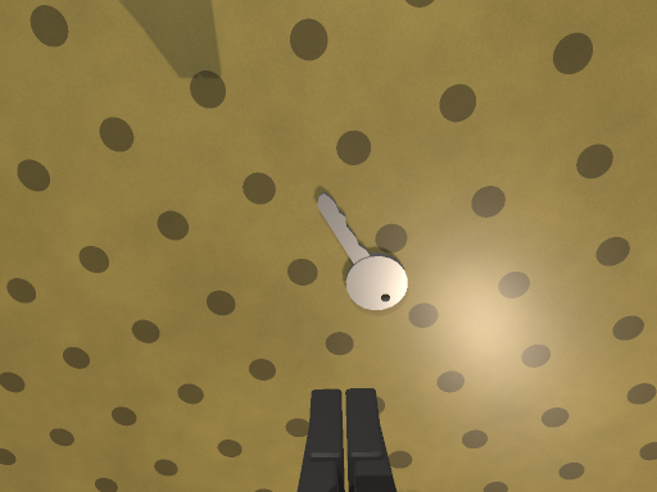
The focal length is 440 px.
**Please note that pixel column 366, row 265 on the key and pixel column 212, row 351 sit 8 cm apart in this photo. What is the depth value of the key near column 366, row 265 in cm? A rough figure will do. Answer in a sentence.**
Seen from the camera, the key near column 366, row 265 lies at a depth of 17 cm.

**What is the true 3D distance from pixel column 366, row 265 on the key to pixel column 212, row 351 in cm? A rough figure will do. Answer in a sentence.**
Pixel column 366, row 265 on the key and pixel column 212, row 351 are 8 cm apart.

